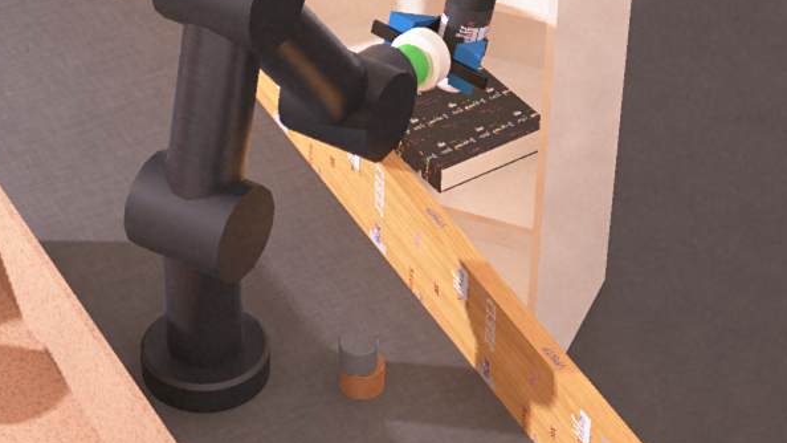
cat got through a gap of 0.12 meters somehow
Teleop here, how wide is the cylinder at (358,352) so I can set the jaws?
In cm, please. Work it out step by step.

Distance from the camera ≈ 228.6 cm
Edges: (339, 352), (378, 352)
Apparent size = 378 - 339 = 39 px
Focal length ≈ 2600 px
Physical size = distance from the camera * apparent size / focal length = 228.6 * 39 / 2600 = 3.4 cm
